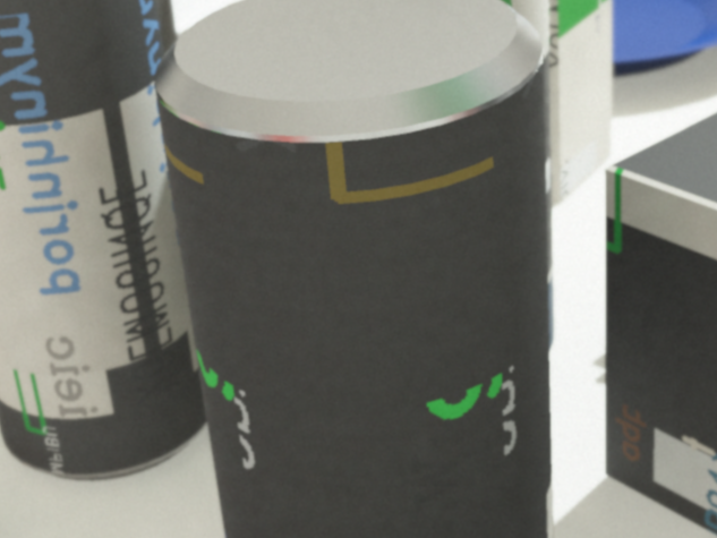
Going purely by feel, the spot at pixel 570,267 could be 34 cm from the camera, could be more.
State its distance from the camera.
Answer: 42.6 cm
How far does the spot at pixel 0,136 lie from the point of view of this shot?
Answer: 30.9 cm
